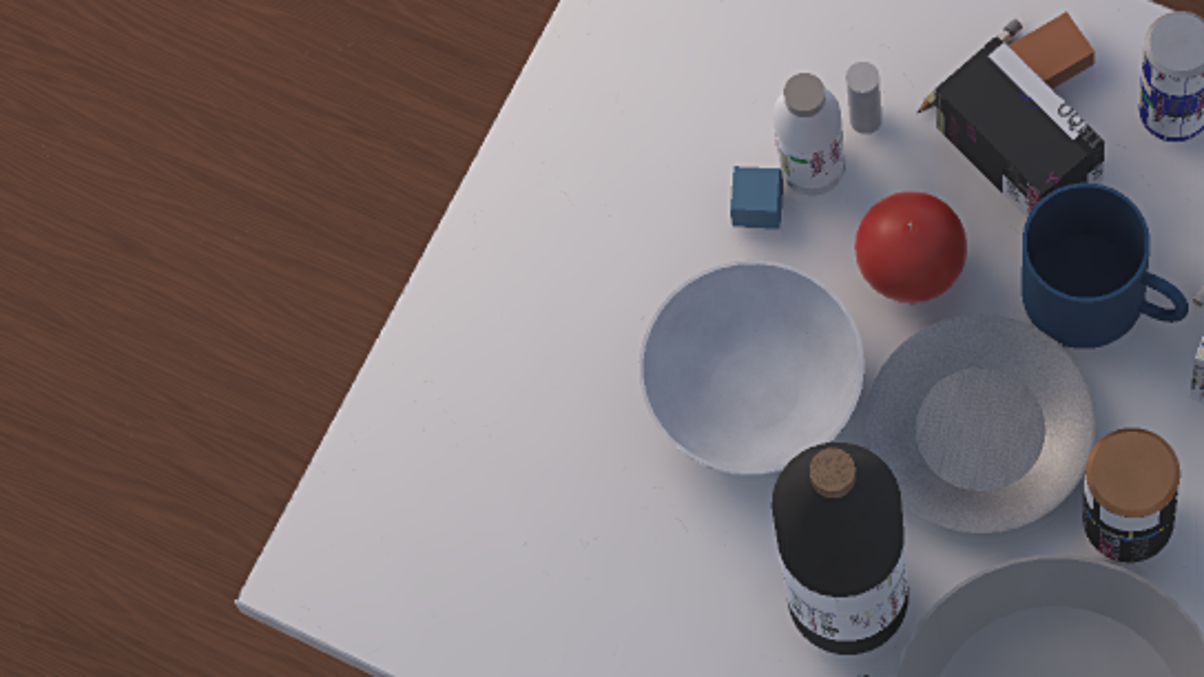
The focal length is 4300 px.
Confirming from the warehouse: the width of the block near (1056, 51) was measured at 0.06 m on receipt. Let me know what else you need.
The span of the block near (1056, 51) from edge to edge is 0.06 m.
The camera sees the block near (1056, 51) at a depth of 4.12 m.
